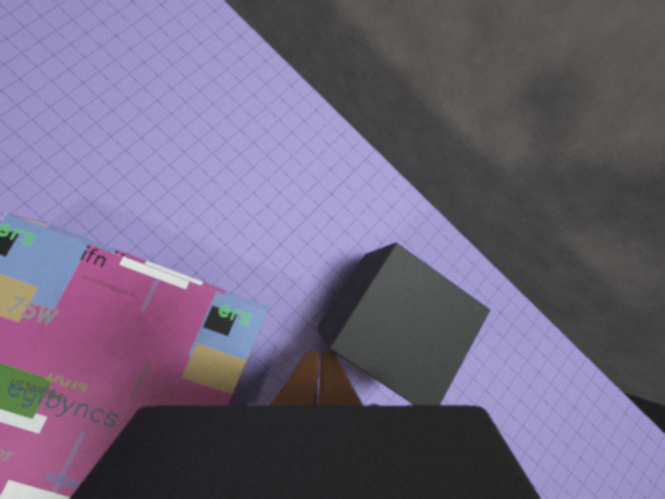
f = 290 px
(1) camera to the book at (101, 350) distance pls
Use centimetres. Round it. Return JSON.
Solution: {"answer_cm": 13}
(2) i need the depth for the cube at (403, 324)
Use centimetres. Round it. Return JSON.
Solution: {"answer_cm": 12}
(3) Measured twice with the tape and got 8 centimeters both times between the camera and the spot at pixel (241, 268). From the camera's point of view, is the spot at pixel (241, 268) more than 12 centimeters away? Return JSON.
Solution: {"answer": false}
